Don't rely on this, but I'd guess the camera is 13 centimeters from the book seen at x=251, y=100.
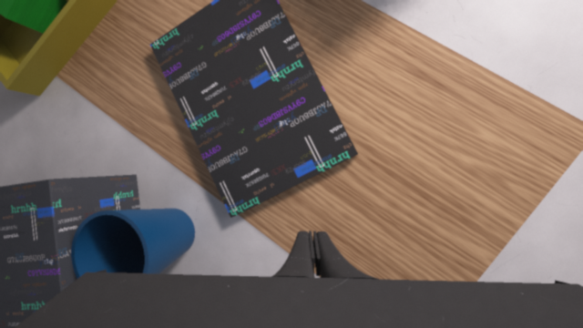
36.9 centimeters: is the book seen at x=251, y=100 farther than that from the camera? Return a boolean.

false

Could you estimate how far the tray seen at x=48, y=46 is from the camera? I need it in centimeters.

28.5 centimeters

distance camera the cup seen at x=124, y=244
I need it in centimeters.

25.5 centimeters

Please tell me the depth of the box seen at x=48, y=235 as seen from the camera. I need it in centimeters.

21 centimeters

